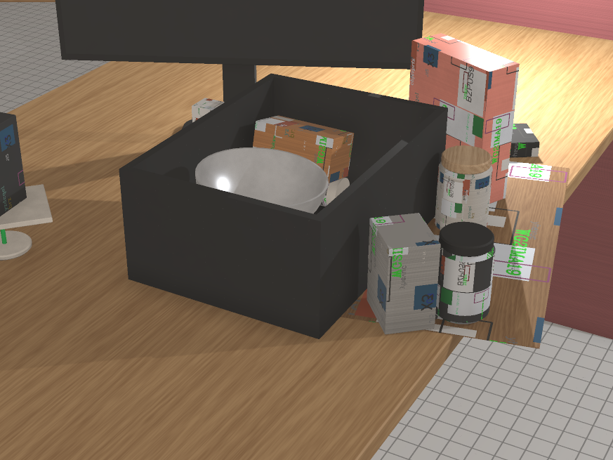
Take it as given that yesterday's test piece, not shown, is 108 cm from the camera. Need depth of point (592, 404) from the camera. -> 248 cm
